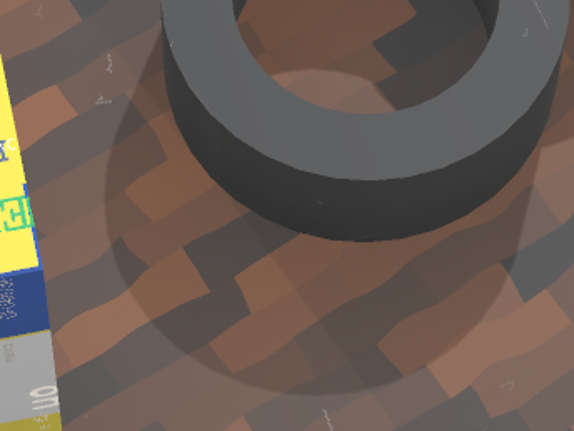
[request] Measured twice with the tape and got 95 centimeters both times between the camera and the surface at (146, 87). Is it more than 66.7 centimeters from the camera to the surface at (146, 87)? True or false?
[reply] True
